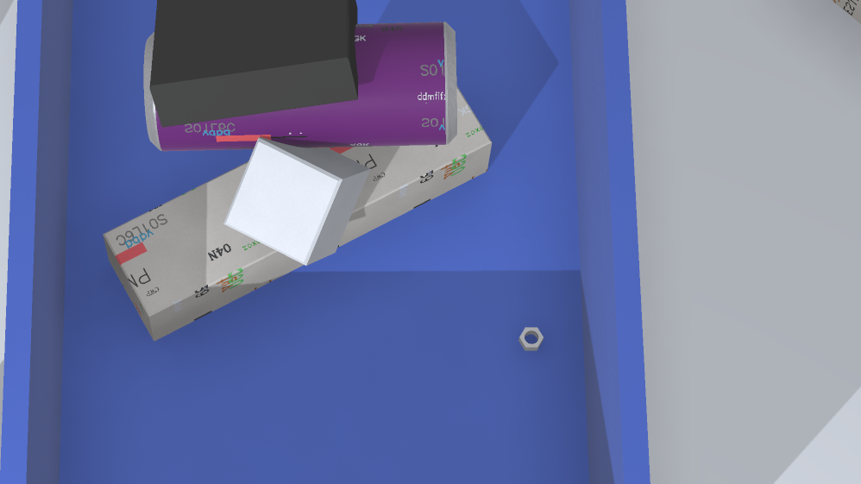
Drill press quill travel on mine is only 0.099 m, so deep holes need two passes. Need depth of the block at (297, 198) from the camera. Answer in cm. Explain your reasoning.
True size ≈ 5.2 cm
Edge pixels: (243, 175), (348, 219)
Size in the image = √((348 - 243)² + (219 - 175)²) = 114 px
Focal length ≈ 2380 px
Distance from the camera = focal length × true size / size in the image = 2380 × 5.2 / 114 = 108.6 cm
